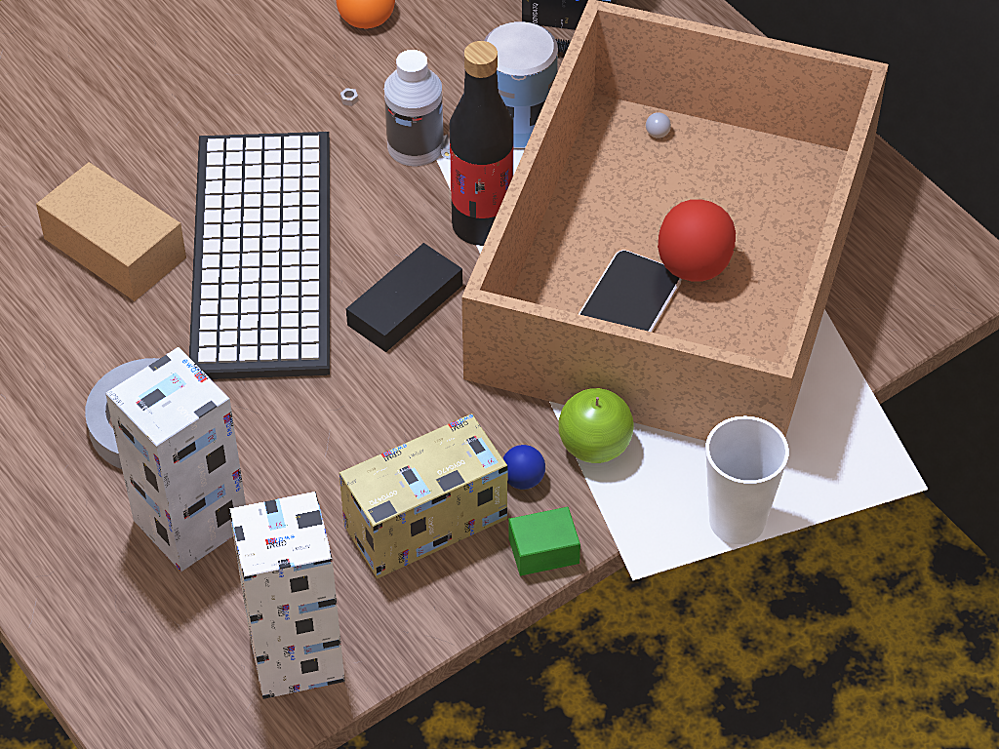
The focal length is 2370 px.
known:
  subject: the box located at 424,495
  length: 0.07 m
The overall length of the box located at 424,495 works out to 0.07 m.
